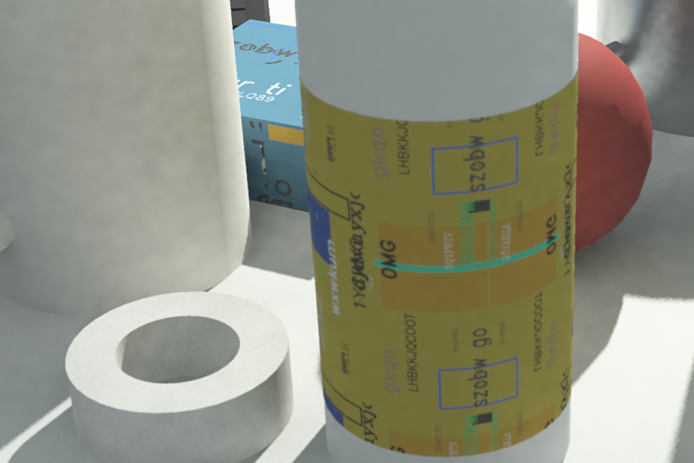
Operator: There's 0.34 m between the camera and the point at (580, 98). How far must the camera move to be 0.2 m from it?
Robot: Going by the figure you gave, it's 0.14 m.
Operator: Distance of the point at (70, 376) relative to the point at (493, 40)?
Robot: It comes to 0.116 m.
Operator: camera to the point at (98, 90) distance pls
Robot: It's 0.332 m away.
